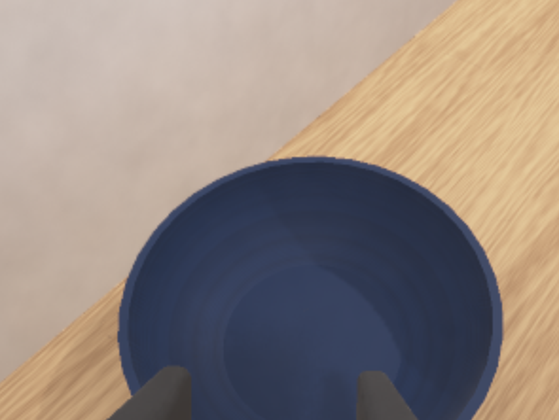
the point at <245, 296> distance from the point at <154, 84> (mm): 285
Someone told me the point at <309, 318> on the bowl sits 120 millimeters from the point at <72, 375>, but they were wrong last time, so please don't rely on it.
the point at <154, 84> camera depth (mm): 464
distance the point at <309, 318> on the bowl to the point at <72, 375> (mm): 85
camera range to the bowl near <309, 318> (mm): 216
